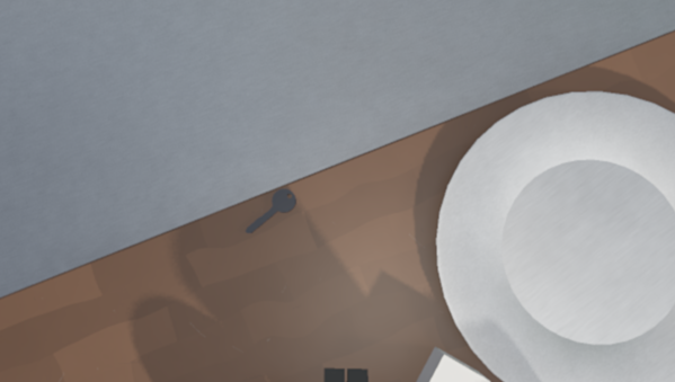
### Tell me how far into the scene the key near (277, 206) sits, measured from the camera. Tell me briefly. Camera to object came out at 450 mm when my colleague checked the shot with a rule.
It's 450 mm.

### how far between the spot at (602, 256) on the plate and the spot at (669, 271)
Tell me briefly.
55 mm

